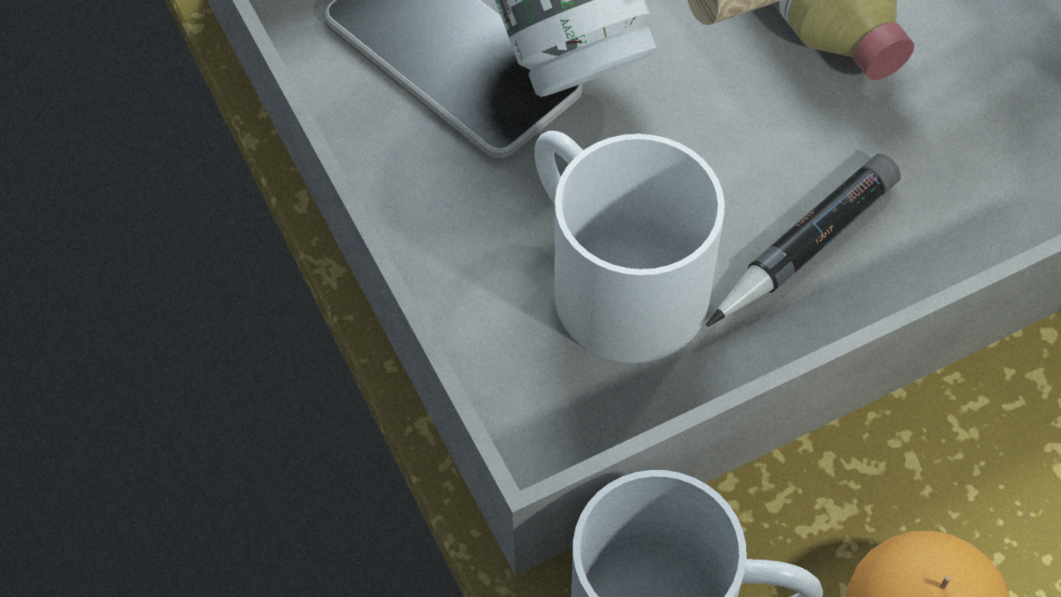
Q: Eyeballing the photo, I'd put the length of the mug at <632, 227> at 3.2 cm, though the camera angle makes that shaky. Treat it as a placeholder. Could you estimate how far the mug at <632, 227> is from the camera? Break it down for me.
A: Actual size: about 11.4 cm
Endpoints: (629, 134), (629, 361)
Size in the image = 361 - 134 = 227 px
Focal length: about 1650 px
Depth = focal length * actual size / size in the image = 1650 * 11.4 / 227 = 82.9 cm
